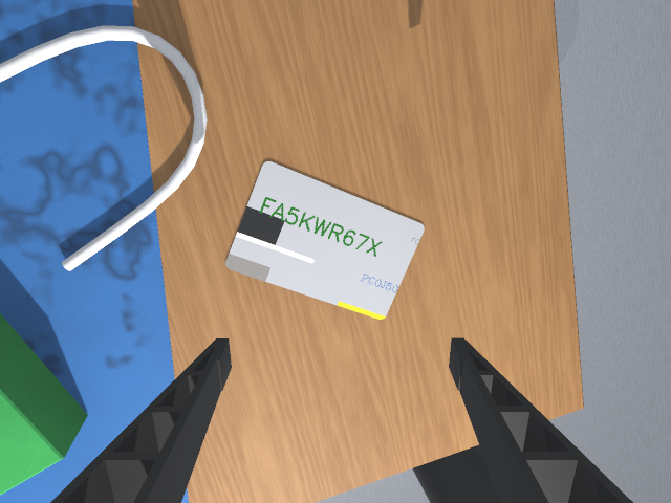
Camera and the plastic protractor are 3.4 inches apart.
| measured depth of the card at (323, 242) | 8.5 inches. |
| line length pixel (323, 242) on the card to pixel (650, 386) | 55.6 inches. |
